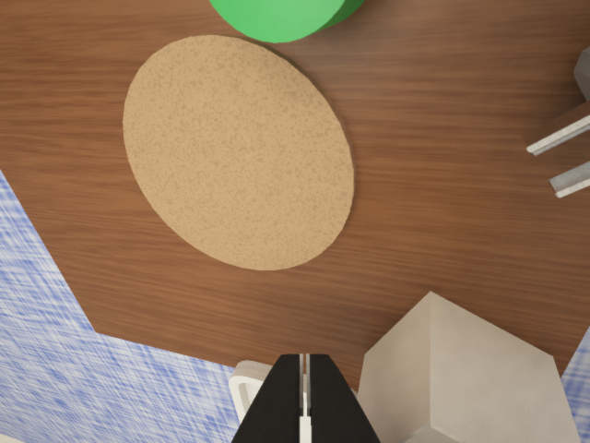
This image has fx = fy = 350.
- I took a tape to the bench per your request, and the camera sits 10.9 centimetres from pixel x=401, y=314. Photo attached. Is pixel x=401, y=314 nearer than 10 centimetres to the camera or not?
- no
